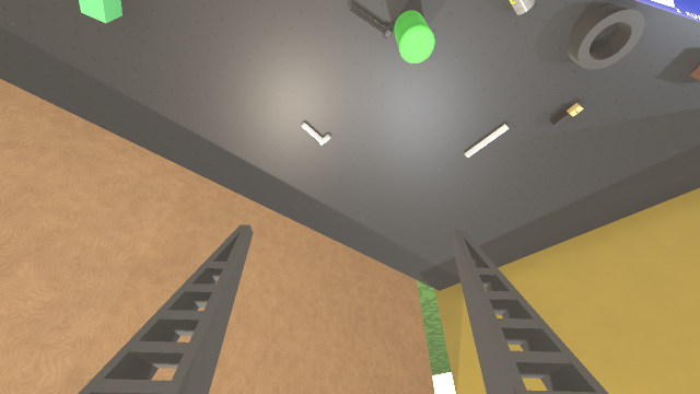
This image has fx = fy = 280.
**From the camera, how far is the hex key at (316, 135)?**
around 0.348 meters

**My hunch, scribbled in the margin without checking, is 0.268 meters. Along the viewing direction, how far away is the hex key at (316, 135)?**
around 0.348 meters

